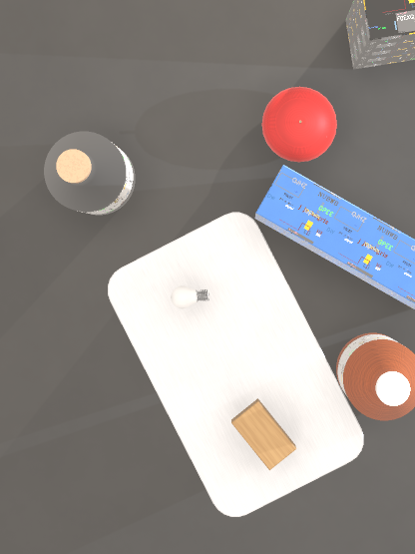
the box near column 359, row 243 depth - 1.76 metres.
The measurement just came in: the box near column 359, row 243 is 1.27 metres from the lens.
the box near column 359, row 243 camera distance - 1.27 metres.
